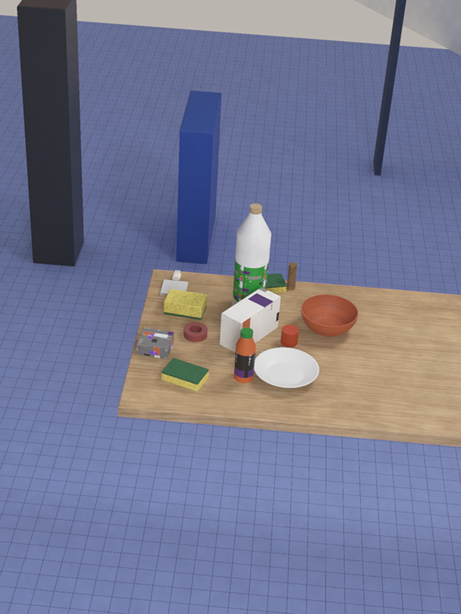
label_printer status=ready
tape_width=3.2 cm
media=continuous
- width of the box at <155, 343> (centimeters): 8
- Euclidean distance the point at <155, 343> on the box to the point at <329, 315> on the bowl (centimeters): 49
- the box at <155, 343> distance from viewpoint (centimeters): 263
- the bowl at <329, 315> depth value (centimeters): 281
